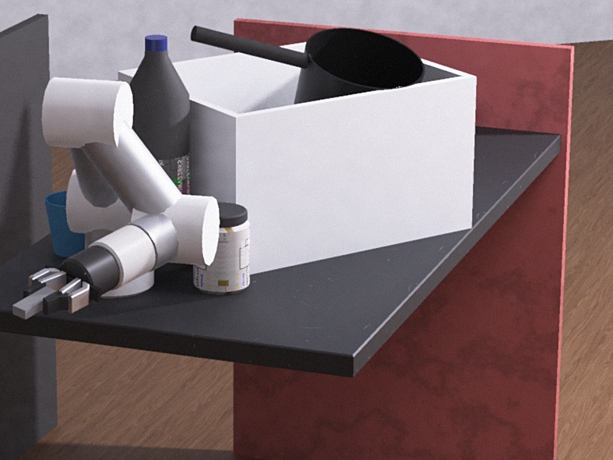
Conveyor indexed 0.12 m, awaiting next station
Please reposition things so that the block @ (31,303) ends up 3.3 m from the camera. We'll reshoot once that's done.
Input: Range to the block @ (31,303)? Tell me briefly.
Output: The camera depth at the block @ (31,303) is 3 m.
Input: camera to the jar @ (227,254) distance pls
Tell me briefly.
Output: The camera is separated from the jar @ (227,254) by 3.2 m.
